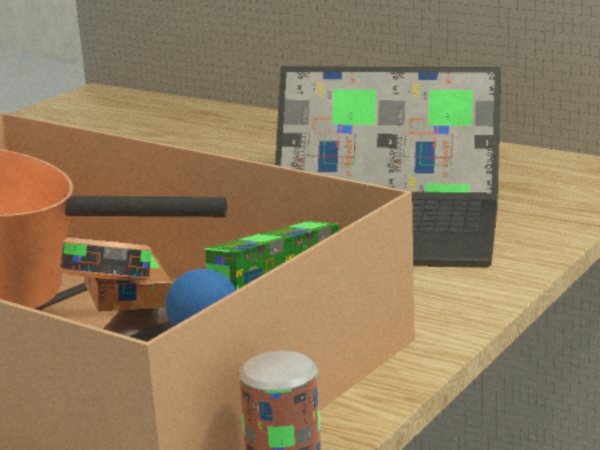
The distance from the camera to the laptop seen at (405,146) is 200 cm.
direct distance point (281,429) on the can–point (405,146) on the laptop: 85.3 cm
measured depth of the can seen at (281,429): 122.4 cm
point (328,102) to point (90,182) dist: 41.4 cm
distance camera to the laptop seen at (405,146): 200 cm
